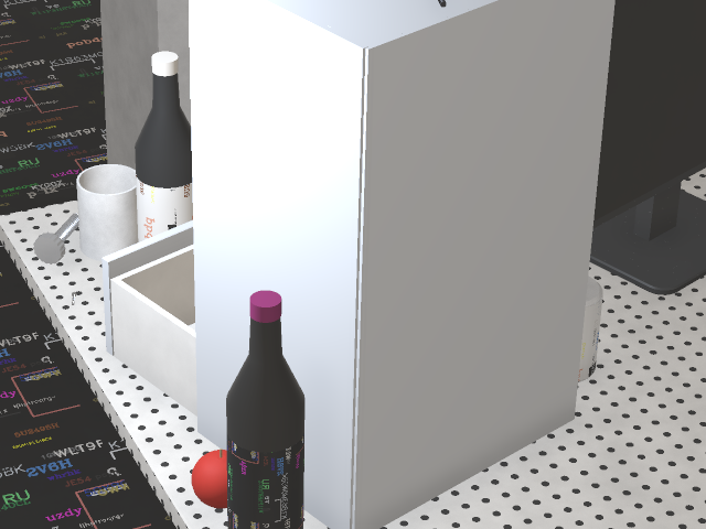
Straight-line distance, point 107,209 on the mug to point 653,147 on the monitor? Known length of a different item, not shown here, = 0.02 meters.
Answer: 0.67 meters.
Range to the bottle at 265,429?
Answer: 1.98 meters.
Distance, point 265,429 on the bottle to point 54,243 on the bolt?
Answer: 0.65 meters.
